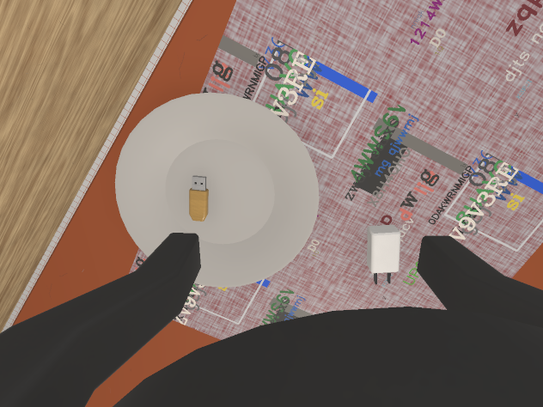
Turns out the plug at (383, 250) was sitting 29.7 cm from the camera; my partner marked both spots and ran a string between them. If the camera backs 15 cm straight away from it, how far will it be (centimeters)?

44.7 cm

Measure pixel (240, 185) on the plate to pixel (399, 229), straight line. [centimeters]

15.6 cm

